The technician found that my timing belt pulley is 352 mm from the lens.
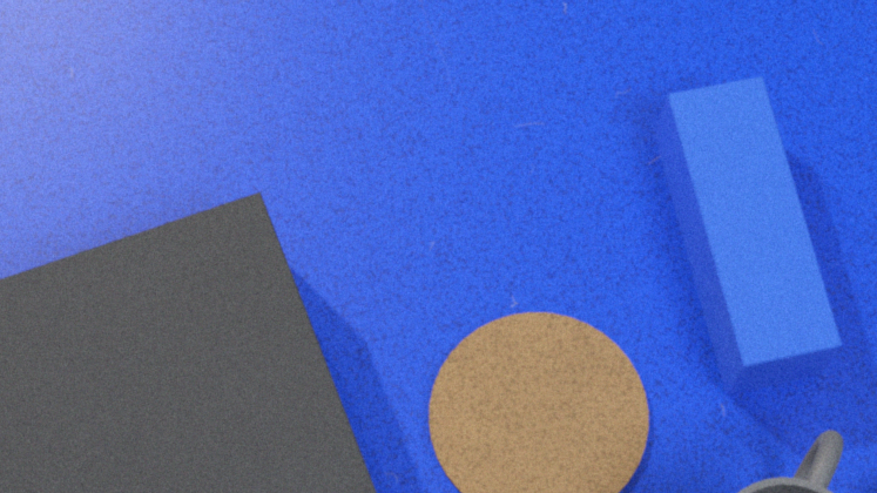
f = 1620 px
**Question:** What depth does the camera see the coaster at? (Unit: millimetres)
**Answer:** Around 750 mm

